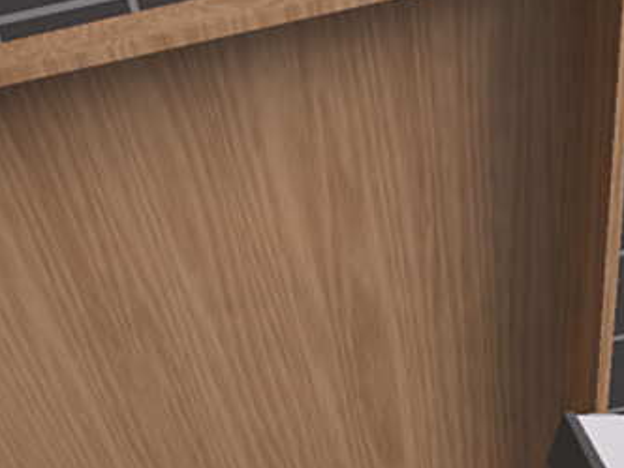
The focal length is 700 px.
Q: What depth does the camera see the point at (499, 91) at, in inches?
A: Estimated at 8.7 inches.
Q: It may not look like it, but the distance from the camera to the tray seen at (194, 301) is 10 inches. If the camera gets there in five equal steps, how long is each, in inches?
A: That comes to 2 inches.
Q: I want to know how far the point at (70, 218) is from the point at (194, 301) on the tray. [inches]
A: It comes to 2.1 inches.
